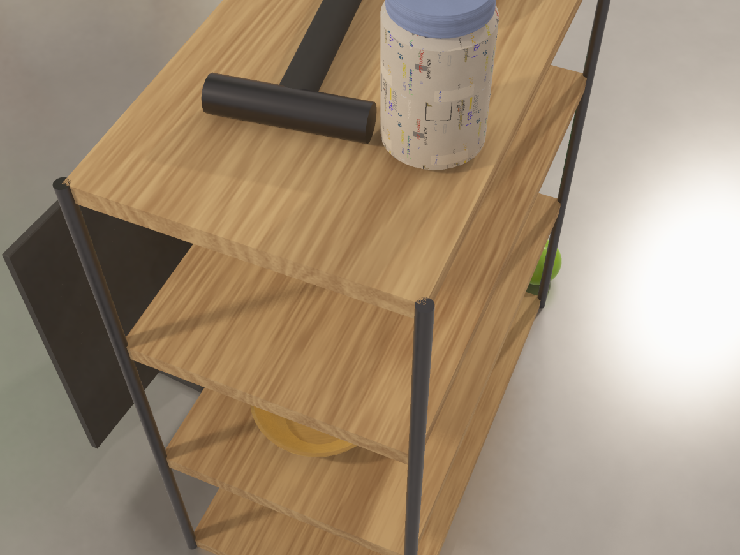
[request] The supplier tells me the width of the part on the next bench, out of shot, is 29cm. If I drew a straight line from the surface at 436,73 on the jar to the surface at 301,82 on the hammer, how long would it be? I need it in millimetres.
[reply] Around 117 mm.
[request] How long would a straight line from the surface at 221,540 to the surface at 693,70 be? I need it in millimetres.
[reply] Estimated: 1009 mm.
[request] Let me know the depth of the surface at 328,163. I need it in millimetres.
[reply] Looks like 617 mm.
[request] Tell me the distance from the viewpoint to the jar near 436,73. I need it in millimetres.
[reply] About 545 mm.
